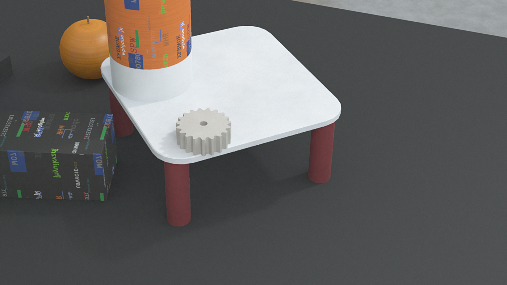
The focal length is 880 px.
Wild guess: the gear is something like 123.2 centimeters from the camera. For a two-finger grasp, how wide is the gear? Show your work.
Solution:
Distance from the camera ≈ 85.7 cm
Edges: (176, 132), (231, 132)
Apparent size = 231 - 176 = 55 px
Physical size = distance from the camera × apparent size / focal length = 85.7 × 55 / 880 = 5.4 cm
